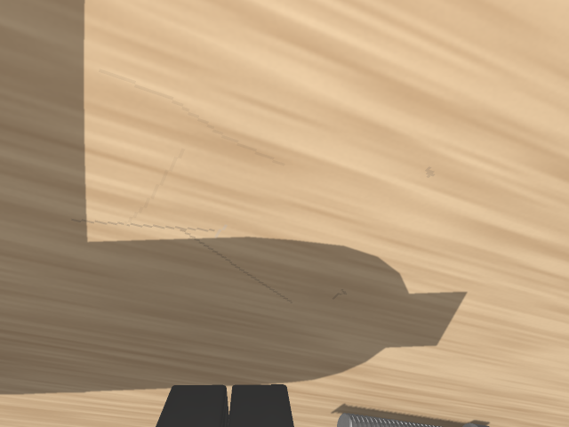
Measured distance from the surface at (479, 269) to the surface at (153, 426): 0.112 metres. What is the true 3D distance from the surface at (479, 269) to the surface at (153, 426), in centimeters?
11.2 cm
